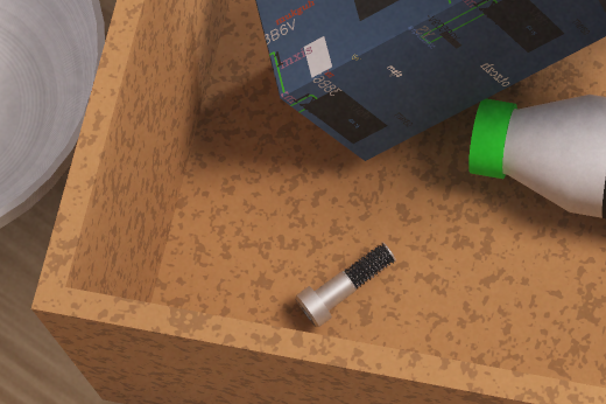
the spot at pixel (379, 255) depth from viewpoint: 95.8 centimetres
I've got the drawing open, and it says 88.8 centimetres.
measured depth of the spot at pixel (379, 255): 88.8 centimetres
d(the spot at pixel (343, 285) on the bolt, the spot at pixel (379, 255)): 1.7 centimetres
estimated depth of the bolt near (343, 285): 88.5 centimetres
